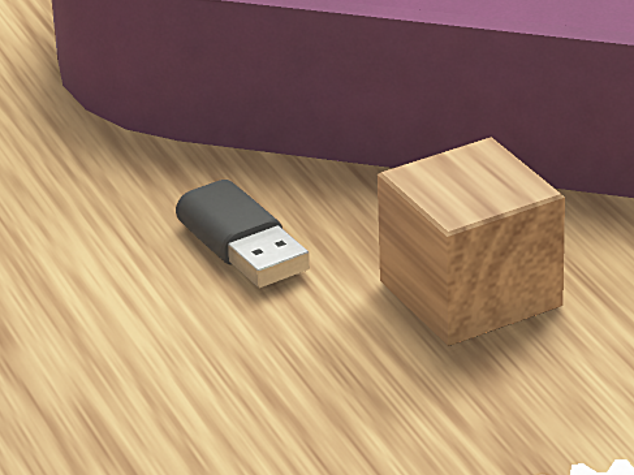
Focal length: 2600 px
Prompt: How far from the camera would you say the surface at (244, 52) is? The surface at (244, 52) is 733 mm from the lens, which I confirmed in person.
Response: 733 mm

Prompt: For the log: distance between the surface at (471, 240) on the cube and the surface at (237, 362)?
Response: about 68 mm

